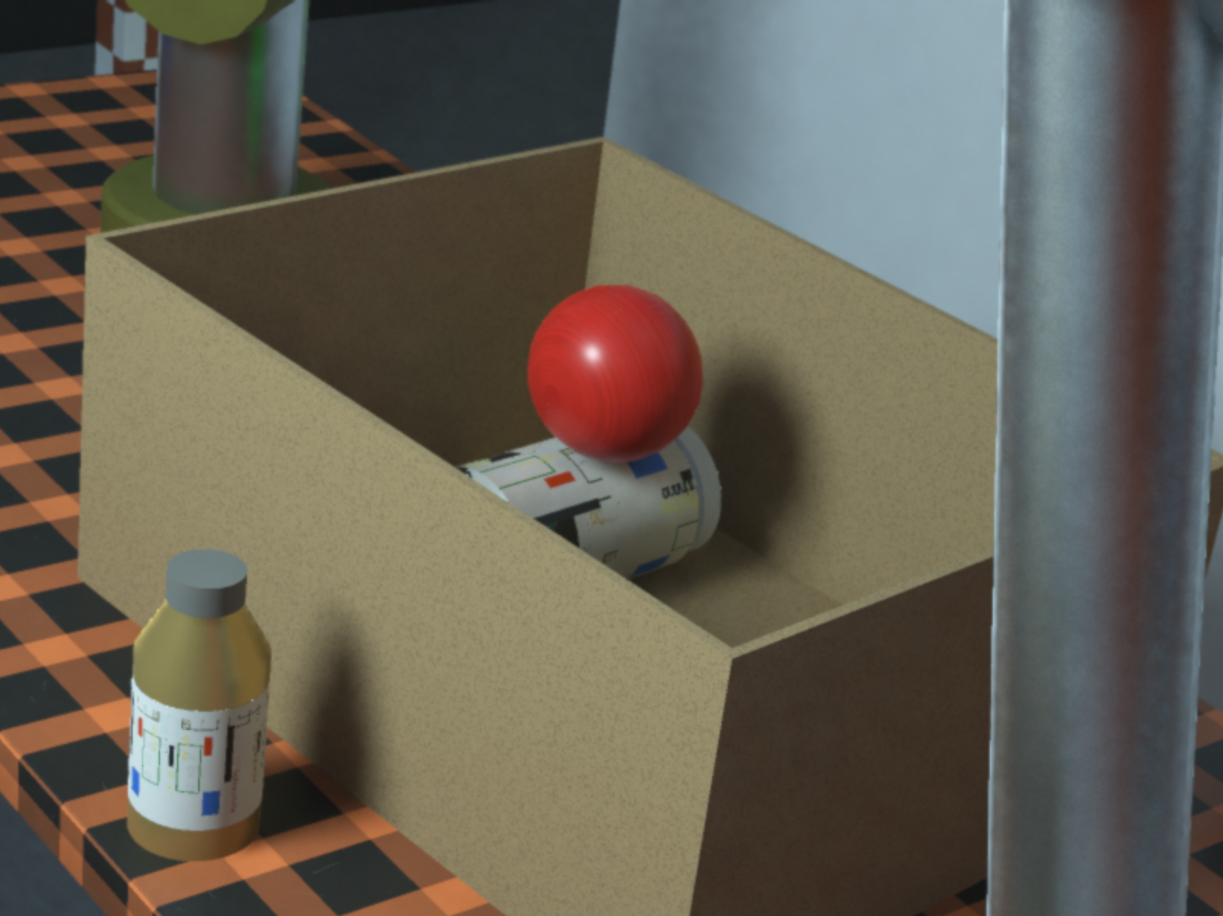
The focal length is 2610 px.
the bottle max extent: 12.6 cm
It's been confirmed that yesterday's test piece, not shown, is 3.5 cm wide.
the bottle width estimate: 5.2 cm
